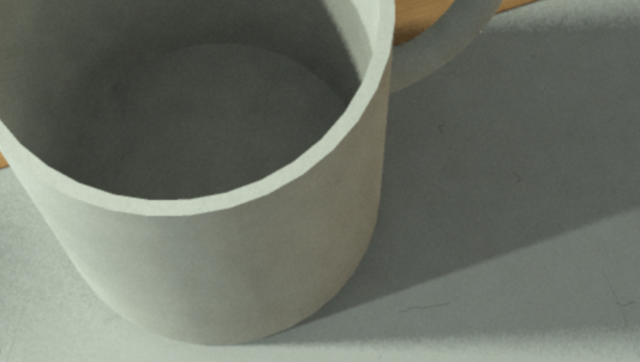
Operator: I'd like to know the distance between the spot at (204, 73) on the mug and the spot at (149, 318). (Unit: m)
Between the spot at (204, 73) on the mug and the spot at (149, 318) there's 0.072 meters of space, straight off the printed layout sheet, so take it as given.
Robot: 0.072 meters
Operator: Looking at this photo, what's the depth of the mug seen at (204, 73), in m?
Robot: 0.39 meters
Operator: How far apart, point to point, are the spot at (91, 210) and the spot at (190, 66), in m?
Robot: 0.125 meters
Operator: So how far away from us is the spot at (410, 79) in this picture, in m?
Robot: 0.363 meters
